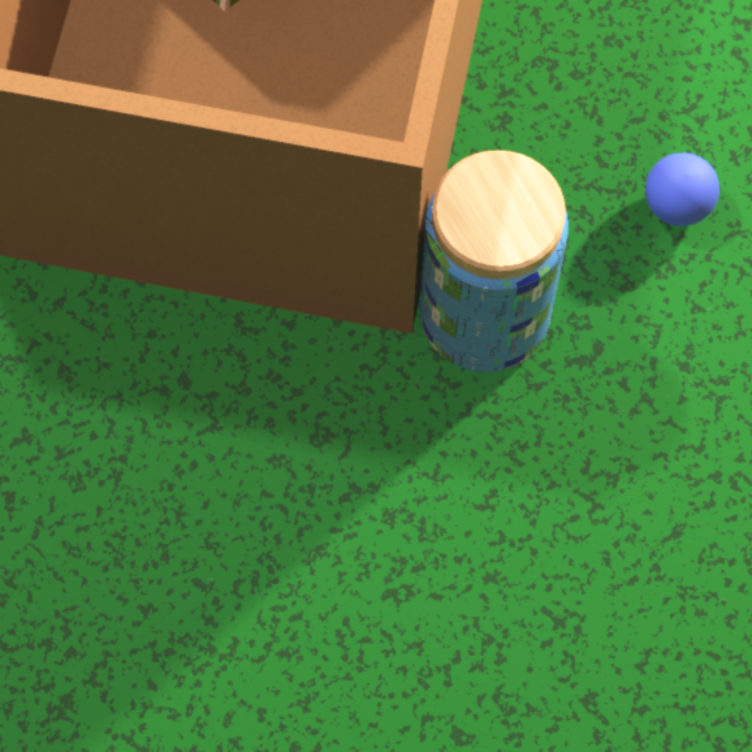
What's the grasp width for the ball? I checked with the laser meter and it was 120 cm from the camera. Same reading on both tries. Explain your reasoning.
Distance = 120.0 cm (as stated)
Edges: (645, 189), (718, 189)
Size in the image = 718 − 645 = 73 px
Focal length ≈ 2310 px
True size = distance × size in the image ÷ focal length = 120.0 × 73 ÷ 2310 = 3.8 cm
